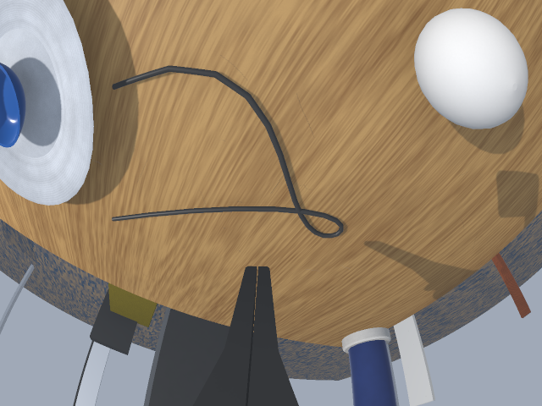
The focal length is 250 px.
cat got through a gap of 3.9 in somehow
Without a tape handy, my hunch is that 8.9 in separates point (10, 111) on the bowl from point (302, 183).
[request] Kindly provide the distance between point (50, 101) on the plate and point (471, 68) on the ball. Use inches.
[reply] ~10.3 in
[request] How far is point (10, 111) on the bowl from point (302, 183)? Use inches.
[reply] ~10.6 in
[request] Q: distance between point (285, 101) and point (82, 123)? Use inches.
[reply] ~5.5 in
